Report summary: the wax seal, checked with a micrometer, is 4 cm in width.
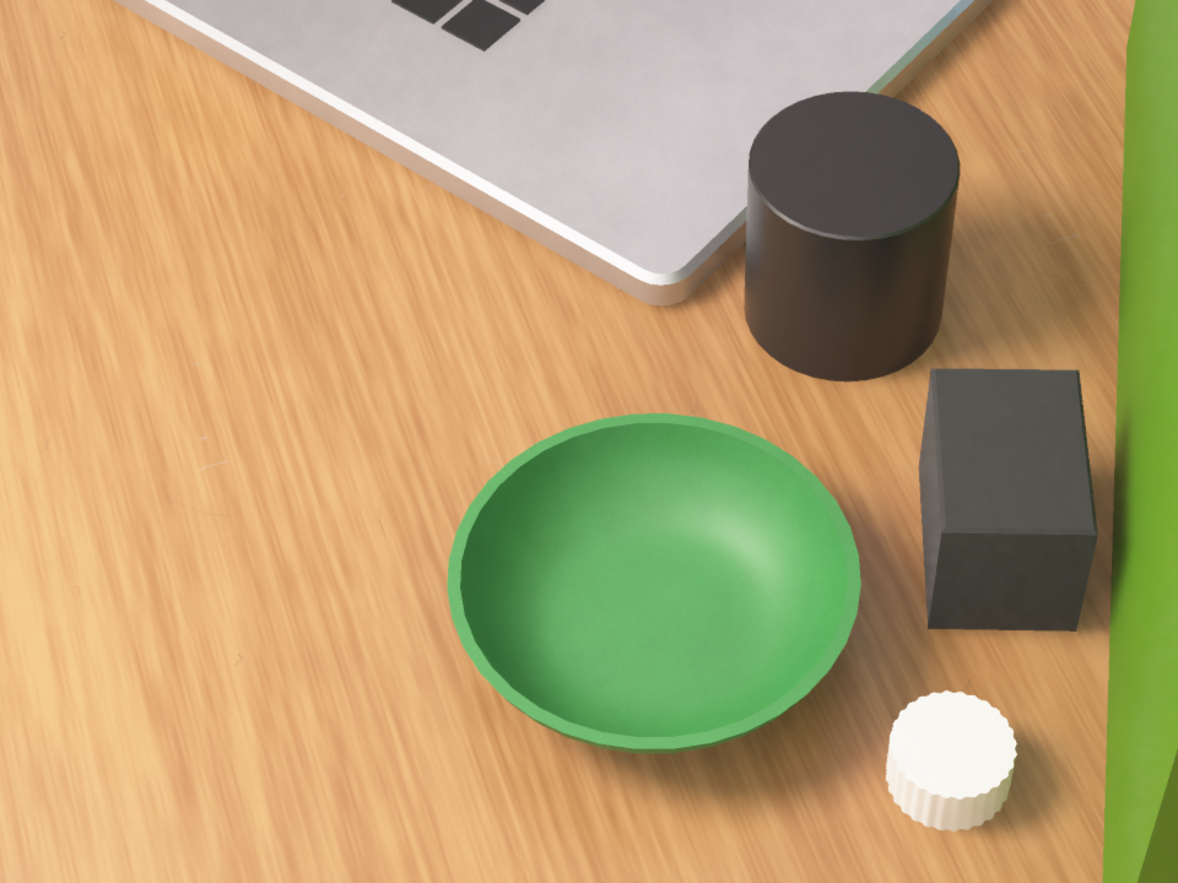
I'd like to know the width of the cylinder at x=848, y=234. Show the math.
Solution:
Depth ≈ 59.5 cm
Opposite edges: (746, 233), (951, 239)
Size in the image = √((951 - 746)² + (239 - 233)²) = 205 px
Focal length ≈ 2430 px
Real size = depth · size in the image / focal length = 59.5 · 205 / 2430 = 5.0 cm
